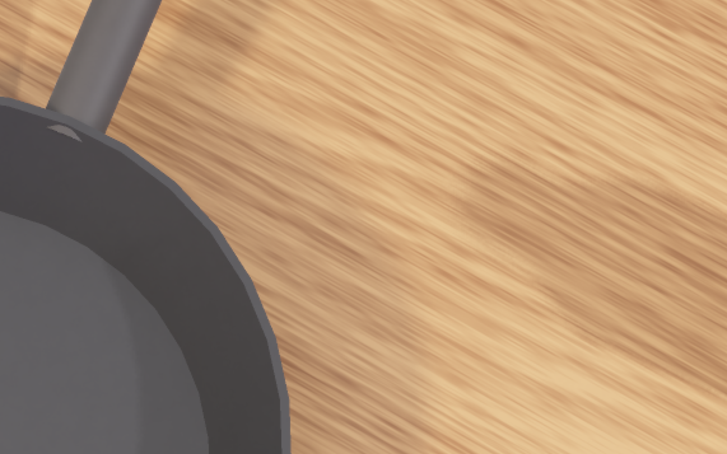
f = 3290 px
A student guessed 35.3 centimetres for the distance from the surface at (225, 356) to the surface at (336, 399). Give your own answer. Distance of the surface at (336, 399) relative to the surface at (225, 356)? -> 4.5 centimetres.
